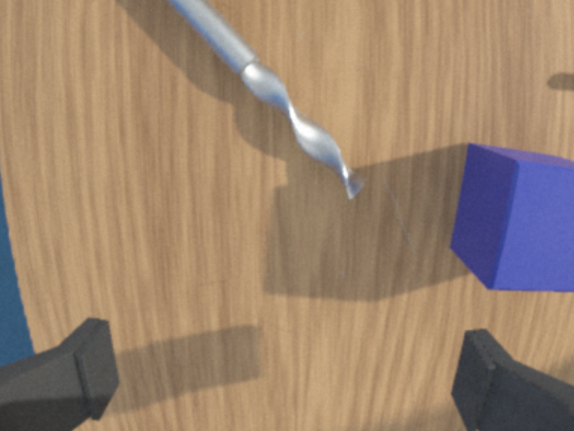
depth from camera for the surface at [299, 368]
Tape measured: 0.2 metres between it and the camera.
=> 0.2 metres.
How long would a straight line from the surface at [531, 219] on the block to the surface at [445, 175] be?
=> 0.047 metres.
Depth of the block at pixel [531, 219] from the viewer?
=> 0.133 metres.
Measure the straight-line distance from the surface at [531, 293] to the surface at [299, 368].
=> 0.113 metres.
